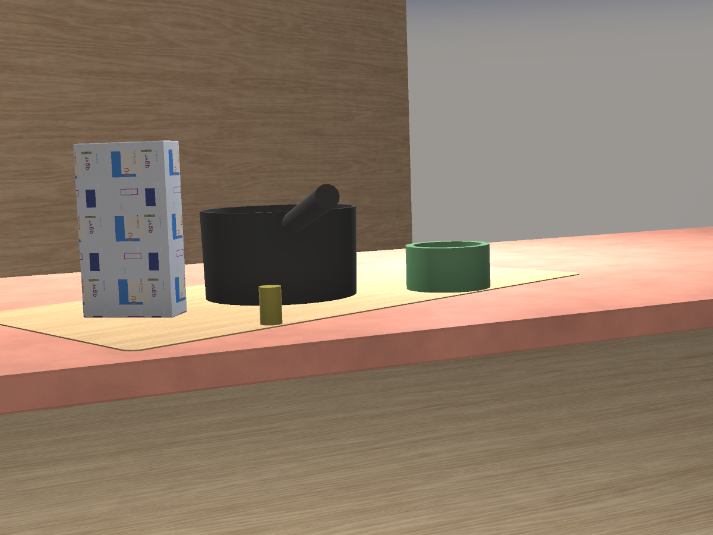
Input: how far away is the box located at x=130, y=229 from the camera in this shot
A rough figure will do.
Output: 101 cm.
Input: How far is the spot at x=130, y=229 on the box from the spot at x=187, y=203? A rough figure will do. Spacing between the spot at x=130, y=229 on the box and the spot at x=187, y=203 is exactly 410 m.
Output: About 412 cm, going by the photo. Is 410 m a typo?
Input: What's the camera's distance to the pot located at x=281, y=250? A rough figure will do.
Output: 106 cm.
